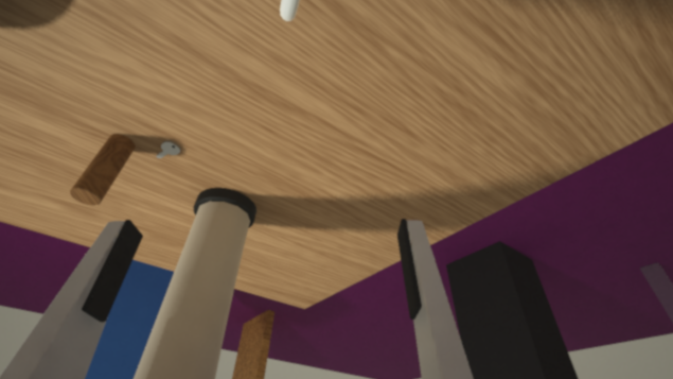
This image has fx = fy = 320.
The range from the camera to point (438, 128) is 37 centimeters.
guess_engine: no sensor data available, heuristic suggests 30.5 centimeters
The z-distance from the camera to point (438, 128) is 37 centimeters.
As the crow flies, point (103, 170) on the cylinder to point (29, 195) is 25.6 centimeters.
